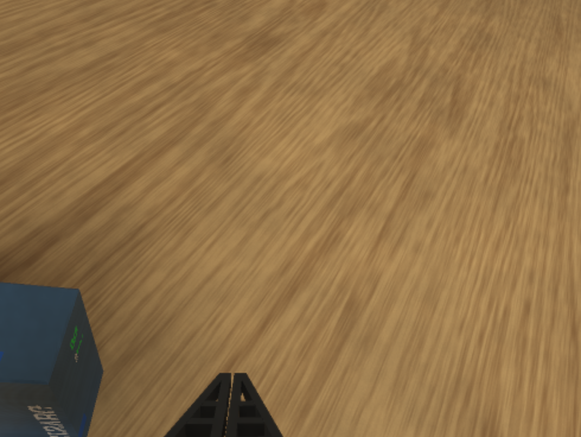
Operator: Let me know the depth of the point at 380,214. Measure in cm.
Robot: 31.2 cm.
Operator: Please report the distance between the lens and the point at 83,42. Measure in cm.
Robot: 36.9 cm.
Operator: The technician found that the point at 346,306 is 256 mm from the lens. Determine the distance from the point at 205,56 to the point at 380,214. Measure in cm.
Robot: 21.8 cm.
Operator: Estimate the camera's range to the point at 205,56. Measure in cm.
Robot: 39.5 cm.
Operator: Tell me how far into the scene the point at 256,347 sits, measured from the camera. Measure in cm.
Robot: 22.8 cm.
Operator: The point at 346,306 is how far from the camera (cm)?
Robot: 25.6 cm.
